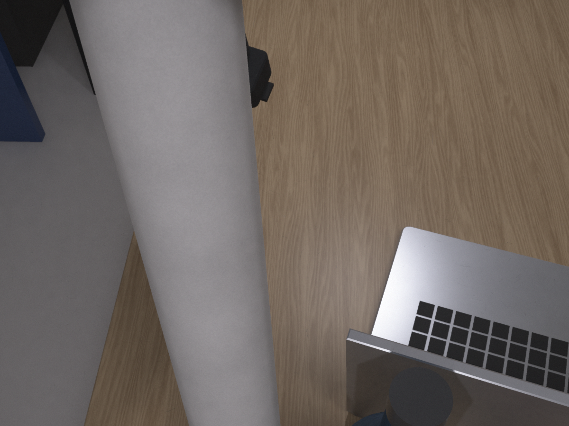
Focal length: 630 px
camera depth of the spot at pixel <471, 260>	69.4 centimeters
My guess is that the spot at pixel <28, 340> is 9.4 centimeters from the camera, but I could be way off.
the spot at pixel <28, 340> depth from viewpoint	168.4 centimeters
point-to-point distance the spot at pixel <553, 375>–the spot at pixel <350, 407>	20.1 centimeters
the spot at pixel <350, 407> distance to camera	57.8 centimeters
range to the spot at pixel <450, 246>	70.7 centimeters
